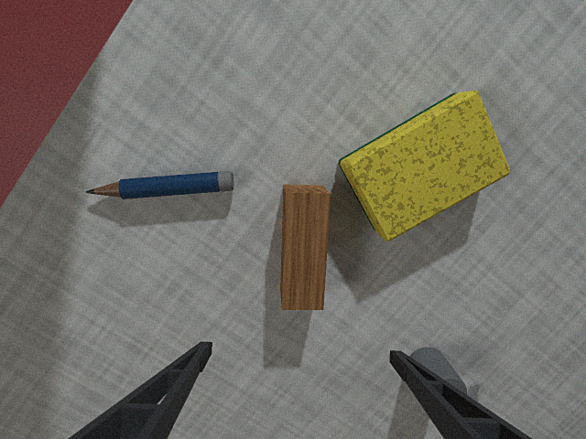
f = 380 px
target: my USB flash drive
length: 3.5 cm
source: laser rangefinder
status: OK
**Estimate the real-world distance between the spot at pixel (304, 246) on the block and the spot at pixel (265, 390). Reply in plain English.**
Around 13.1 cm, point to point.

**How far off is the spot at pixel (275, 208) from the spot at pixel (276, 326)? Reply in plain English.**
8.8 cm

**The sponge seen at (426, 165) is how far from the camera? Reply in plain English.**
Approximately 22.3 cm.

